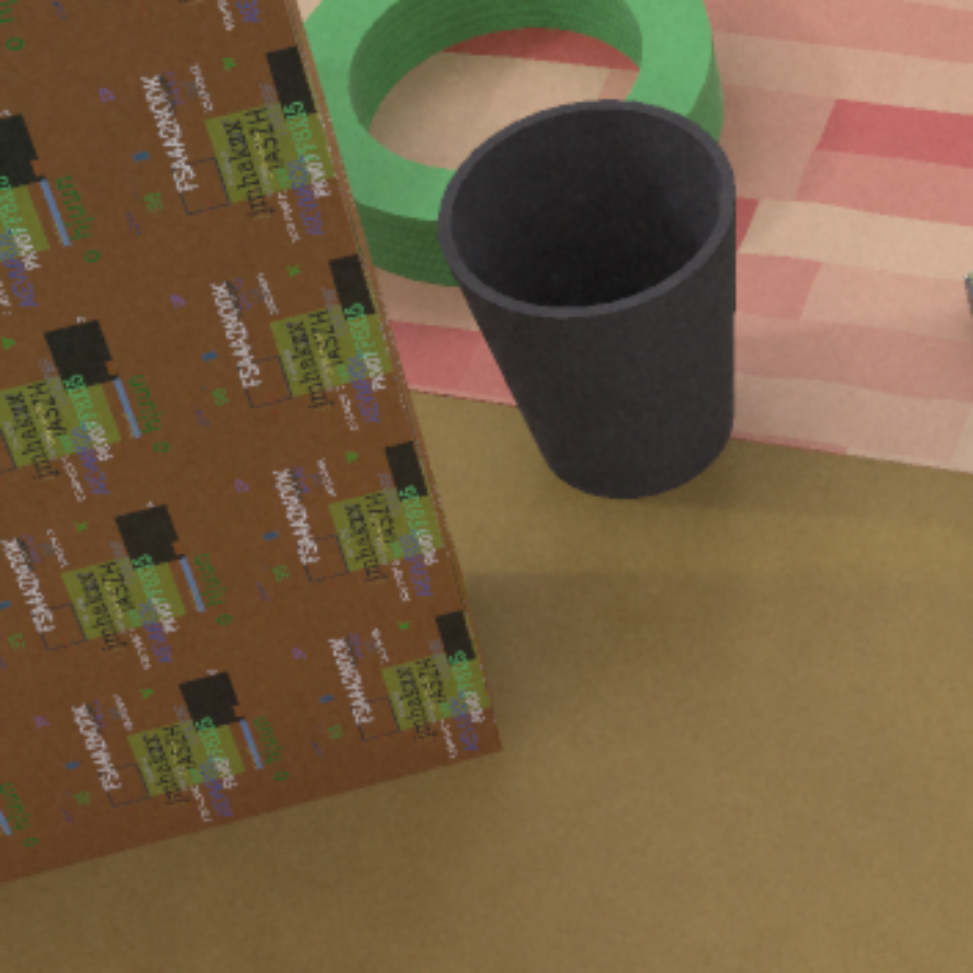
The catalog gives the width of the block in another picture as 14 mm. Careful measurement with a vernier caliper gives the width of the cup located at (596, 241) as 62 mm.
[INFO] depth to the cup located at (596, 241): 960 mm
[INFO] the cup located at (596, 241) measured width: 62 mm
